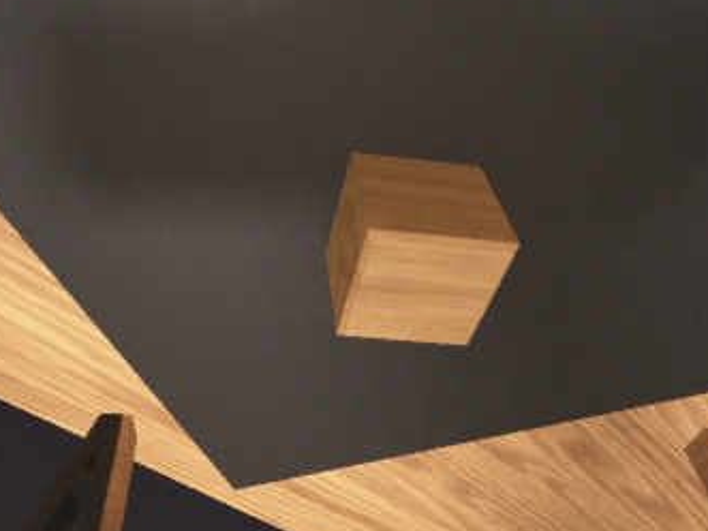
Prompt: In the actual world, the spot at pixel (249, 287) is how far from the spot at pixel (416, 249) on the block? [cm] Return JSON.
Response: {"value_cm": 6.8}

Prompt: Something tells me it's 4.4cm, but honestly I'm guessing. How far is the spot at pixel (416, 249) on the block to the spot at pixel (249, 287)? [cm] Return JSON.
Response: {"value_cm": 6.8}

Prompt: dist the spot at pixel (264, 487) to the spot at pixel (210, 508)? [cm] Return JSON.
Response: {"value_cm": 51.8}

